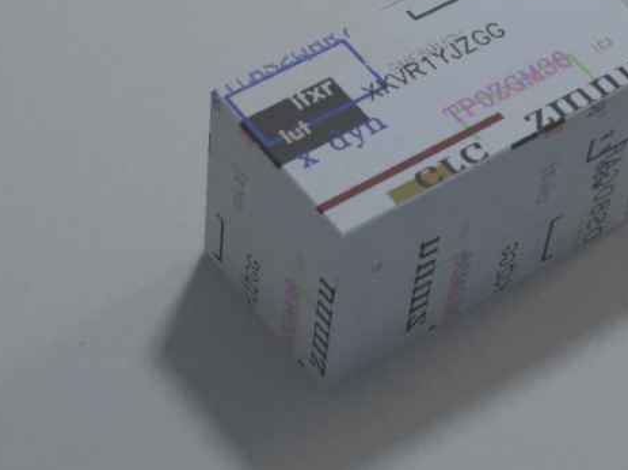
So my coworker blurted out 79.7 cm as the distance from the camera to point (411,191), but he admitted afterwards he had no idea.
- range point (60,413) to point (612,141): 19.2 cm
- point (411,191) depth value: 63.1 cm
